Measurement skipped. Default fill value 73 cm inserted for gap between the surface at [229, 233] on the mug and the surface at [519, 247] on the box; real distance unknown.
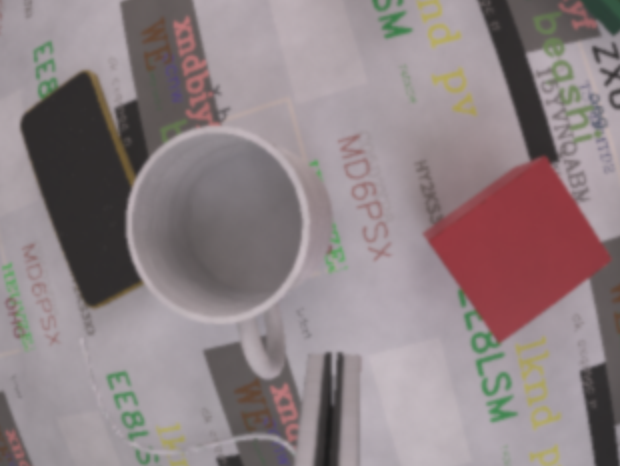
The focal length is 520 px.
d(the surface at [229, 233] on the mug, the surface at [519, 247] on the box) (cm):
16
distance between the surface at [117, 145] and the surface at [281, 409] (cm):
19
